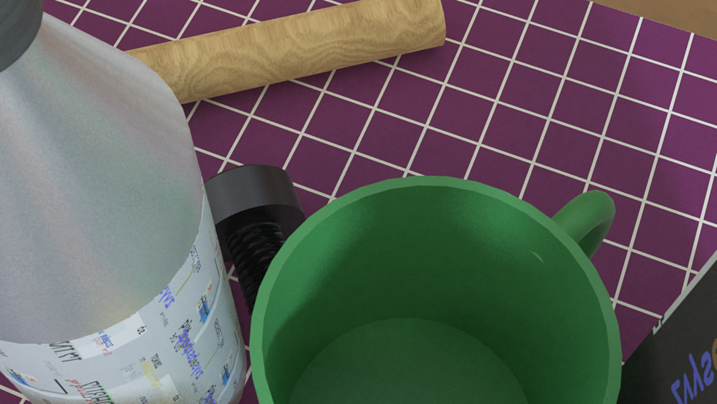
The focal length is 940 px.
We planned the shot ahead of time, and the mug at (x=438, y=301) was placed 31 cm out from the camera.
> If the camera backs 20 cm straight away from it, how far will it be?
51 cm
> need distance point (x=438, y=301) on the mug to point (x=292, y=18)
12.7 cm
